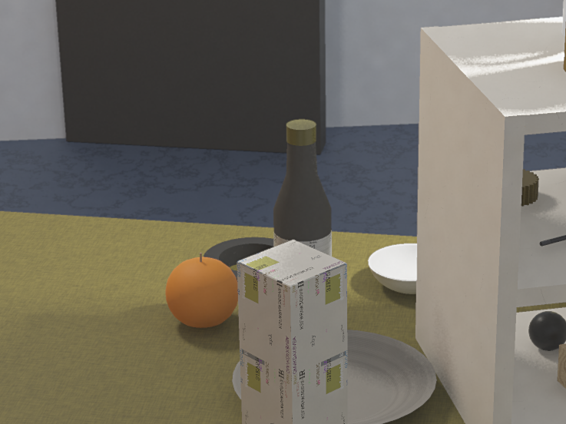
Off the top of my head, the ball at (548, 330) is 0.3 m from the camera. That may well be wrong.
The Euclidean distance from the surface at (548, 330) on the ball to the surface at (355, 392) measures 0.2 m.
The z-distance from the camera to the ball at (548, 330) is 1.6 m.
